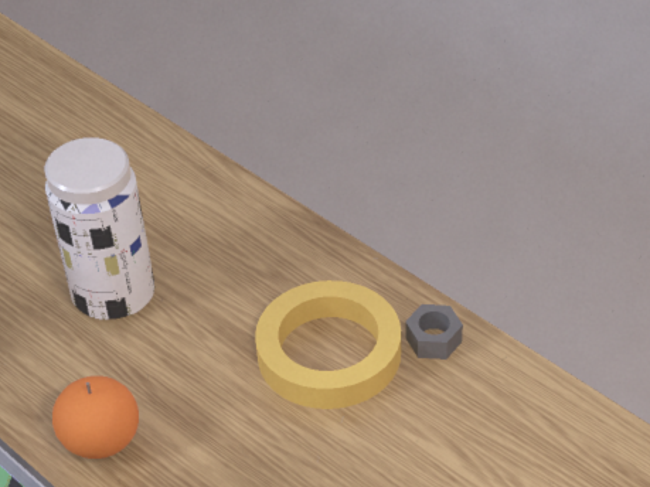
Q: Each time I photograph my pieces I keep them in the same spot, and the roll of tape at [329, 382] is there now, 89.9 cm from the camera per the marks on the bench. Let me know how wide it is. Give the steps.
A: Depth ≈ 89.9 cm (your figure)
Opposite edges: (257, 344), (400, 344)
Size in pixels = 400 - 257 = 143 px
Focal length ≈ 1570 px
Actual size = depth · size in pixels / focal length = 89.9 · 143 / 1570 = 8.2 cm
